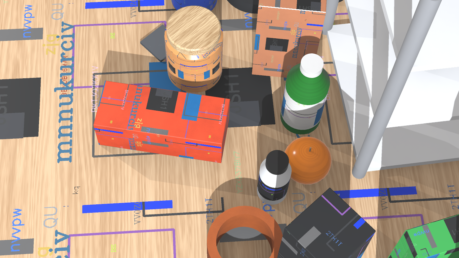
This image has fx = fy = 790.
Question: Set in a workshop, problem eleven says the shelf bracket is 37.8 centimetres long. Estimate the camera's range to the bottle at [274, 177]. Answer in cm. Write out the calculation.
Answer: True size ≈ 4.1 cm
Endpoints: (259, 174), (289, 180)
Apparent size = √((289 - 259)² + (180 - 174)²) = 31 px
Depth = focal length · true size / apparent size = 790 · 4.1 / 31 = 104.5 cm
